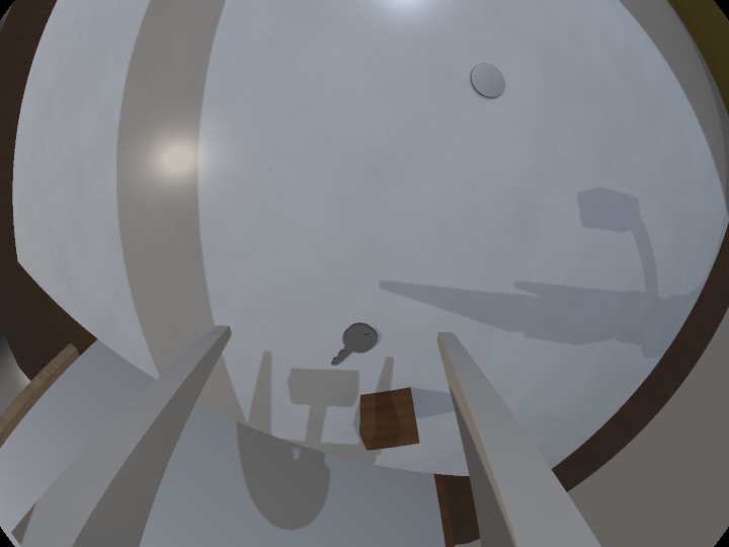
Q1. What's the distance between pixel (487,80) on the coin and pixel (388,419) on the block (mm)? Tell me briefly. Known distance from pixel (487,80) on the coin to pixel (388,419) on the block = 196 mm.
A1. I get 196 mm.

